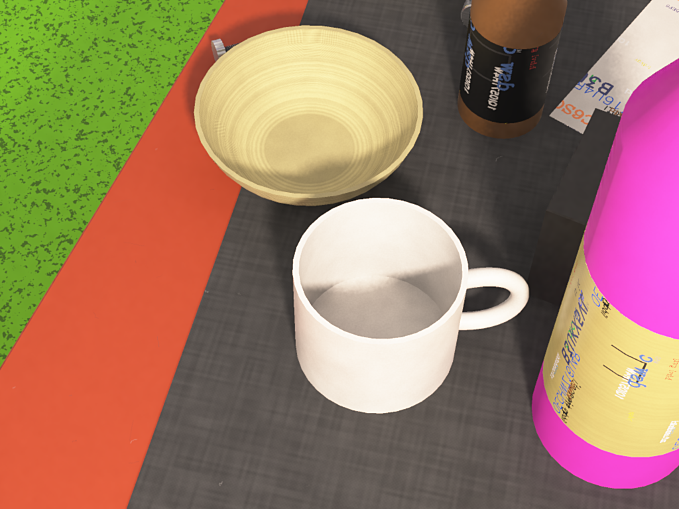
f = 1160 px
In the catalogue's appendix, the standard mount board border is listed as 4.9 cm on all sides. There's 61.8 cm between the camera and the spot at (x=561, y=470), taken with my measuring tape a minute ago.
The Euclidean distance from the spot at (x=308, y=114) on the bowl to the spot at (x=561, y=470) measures 28.3 cm.
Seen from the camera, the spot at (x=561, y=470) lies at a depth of 61.8 cm.
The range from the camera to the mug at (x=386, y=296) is 67.4 cm.
